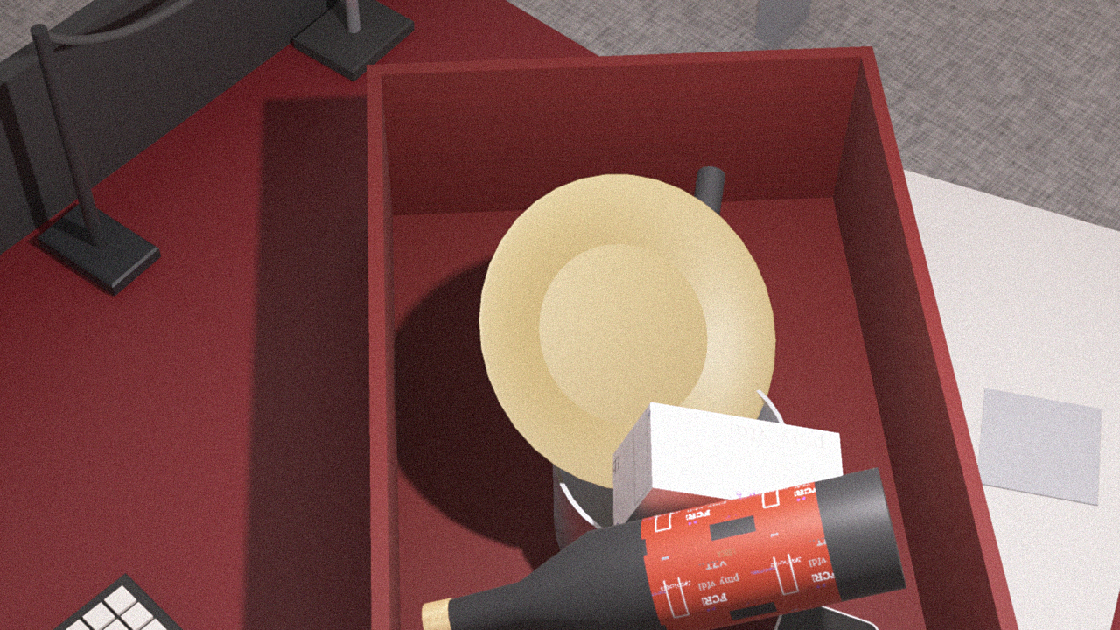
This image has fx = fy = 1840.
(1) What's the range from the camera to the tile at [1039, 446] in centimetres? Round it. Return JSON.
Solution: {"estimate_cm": 143}
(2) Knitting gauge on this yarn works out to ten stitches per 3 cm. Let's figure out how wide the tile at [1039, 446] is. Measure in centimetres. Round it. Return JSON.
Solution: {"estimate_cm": 9}
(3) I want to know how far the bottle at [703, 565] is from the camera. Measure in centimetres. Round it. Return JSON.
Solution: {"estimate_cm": 112}
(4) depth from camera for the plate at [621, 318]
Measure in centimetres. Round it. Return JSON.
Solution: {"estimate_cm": 132}
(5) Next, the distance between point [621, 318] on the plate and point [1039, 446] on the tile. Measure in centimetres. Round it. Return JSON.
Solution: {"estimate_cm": 36}
